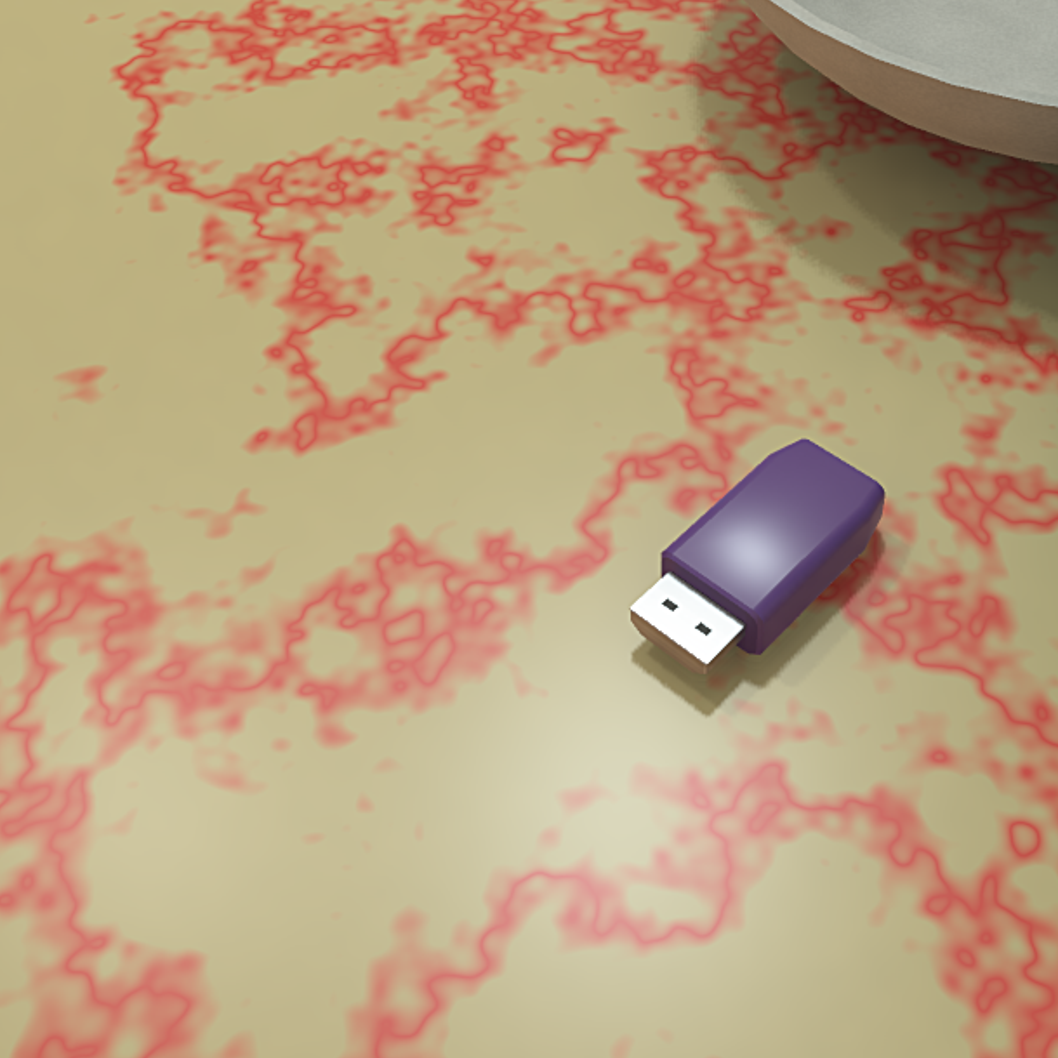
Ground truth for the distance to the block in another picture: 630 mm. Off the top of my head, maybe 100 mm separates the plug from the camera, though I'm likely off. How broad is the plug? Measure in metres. roughly 0.02 metres
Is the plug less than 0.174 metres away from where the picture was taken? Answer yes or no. no
